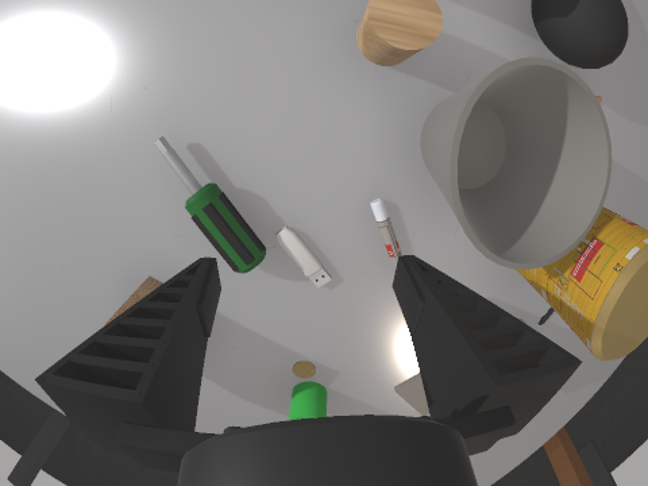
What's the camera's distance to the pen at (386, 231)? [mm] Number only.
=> 202
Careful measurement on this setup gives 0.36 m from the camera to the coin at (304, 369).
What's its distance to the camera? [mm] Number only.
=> 360
